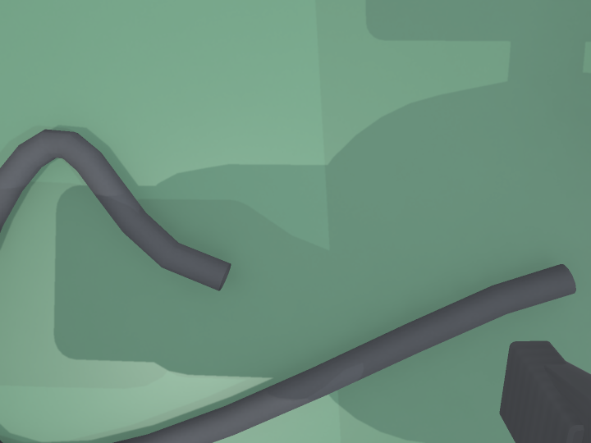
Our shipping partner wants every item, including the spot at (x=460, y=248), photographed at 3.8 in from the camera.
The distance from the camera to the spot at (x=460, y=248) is 4.7 in.
